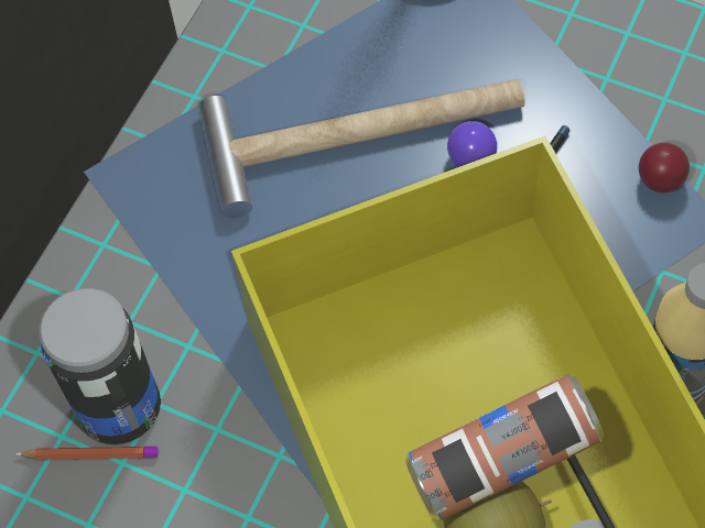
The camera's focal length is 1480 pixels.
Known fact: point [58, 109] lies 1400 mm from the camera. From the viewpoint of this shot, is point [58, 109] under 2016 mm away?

yes

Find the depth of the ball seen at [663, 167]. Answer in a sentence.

The camera is 1059 mm from the ball seen at [663, 167].

